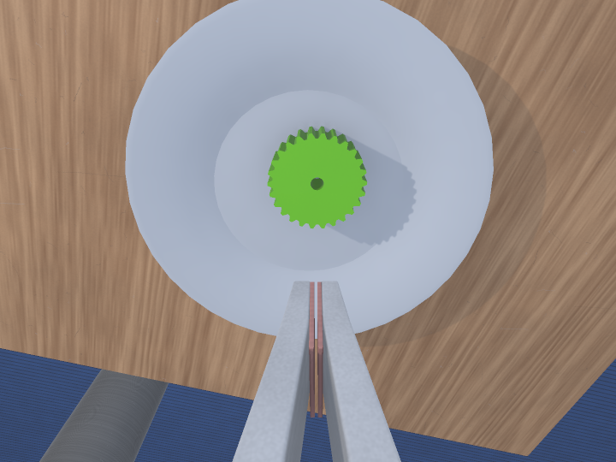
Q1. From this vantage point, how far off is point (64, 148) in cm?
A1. 18.3 cm

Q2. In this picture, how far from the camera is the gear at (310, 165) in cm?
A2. 16.4 cm

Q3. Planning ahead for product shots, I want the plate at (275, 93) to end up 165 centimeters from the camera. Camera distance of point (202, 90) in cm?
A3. 15.8 cm

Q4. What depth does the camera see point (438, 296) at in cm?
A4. 22.1 cm

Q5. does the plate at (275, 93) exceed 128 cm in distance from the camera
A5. No

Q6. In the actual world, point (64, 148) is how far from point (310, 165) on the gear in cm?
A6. 12.8 cm

